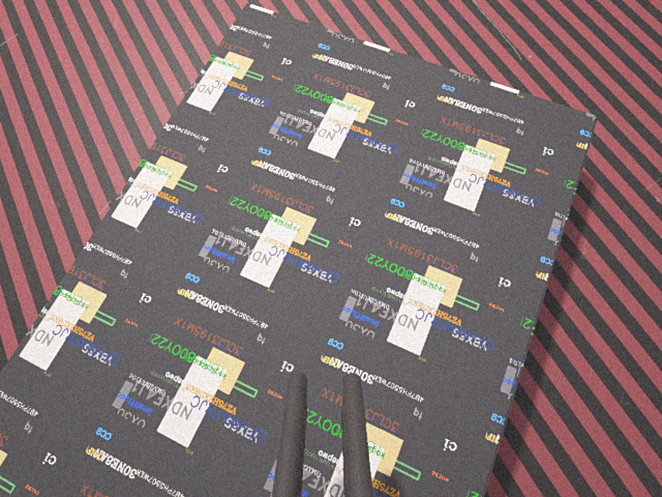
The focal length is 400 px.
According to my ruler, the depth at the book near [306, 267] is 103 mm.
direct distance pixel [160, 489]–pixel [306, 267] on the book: 59 mm.
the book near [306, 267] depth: 103 mm.
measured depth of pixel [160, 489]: 89 mm.
